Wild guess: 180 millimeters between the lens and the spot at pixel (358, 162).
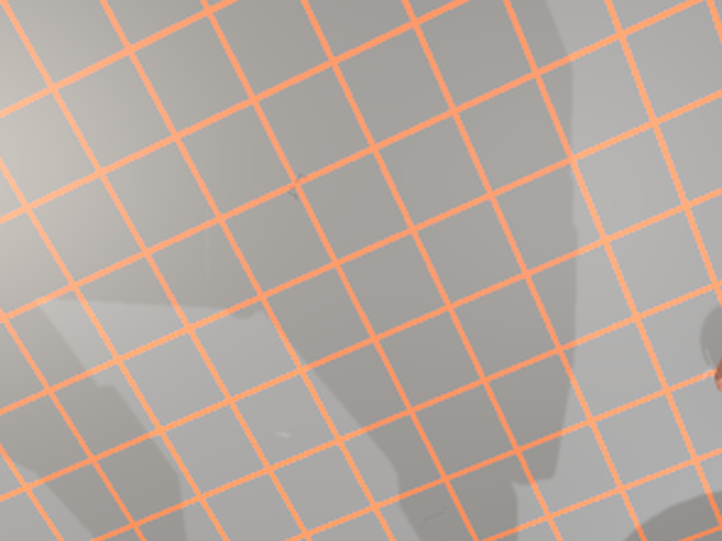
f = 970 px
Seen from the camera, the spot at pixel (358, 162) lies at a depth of 136 millimeters.
